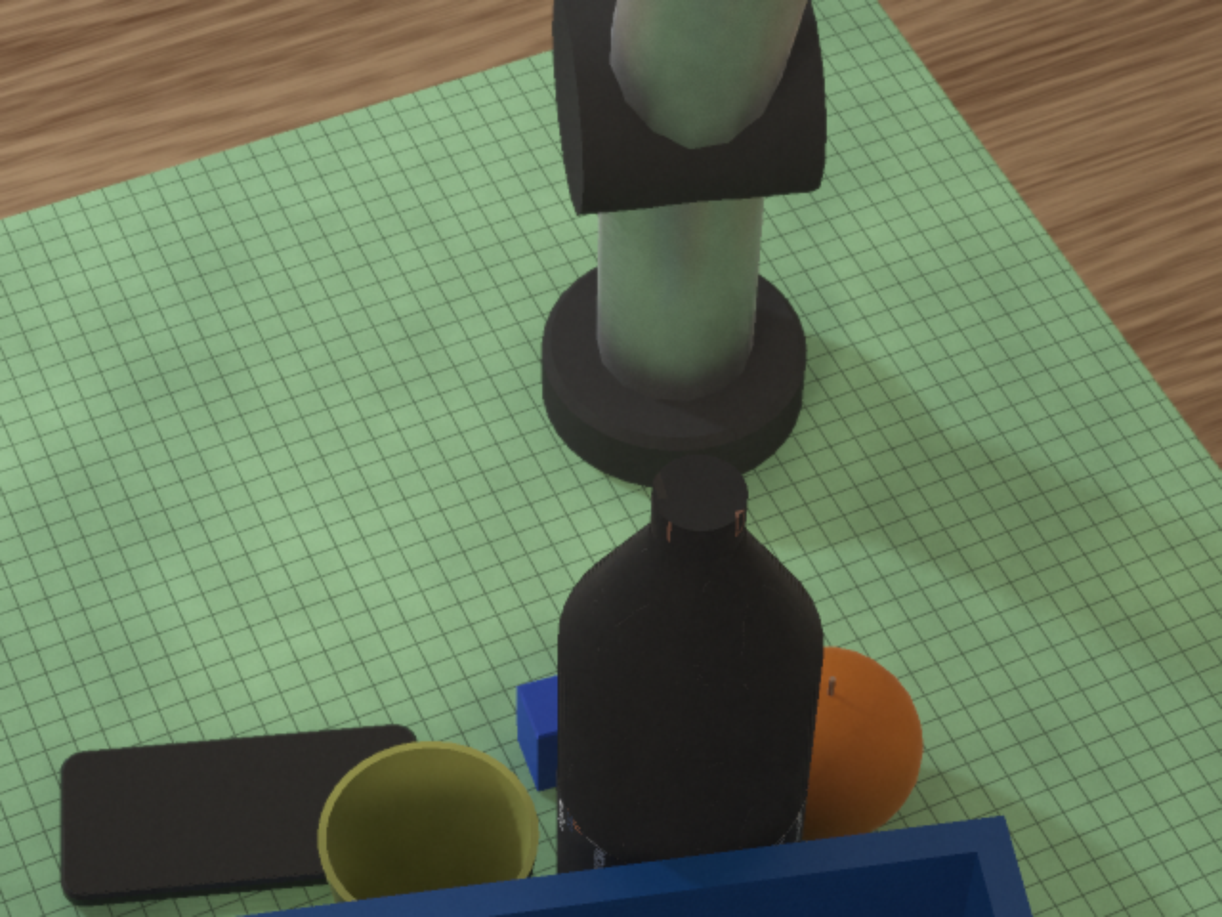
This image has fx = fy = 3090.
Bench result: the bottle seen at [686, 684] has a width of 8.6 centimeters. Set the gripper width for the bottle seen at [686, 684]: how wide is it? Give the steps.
True size = 8.6 cm, as given
So the width is 8.6 cm.
